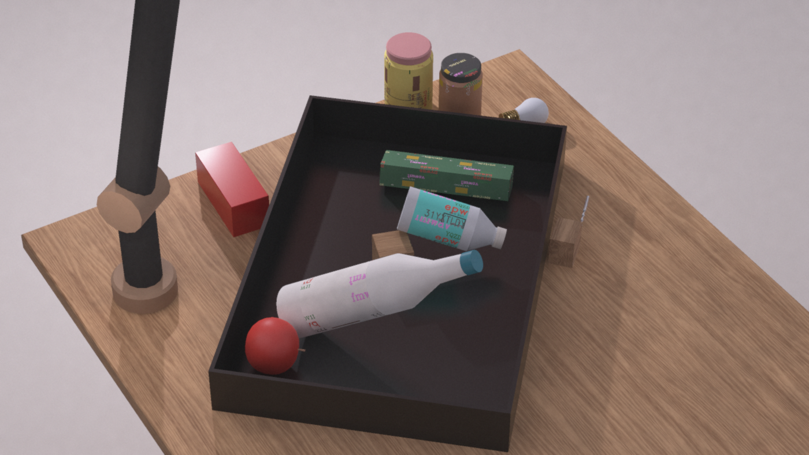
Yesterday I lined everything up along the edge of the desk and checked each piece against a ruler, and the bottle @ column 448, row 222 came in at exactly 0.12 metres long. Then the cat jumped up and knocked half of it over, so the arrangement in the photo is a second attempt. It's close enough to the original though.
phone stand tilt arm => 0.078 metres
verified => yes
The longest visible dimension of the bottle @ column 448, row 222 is 0.12 metres.
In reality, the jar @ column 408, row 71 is 0.06 metres wide.
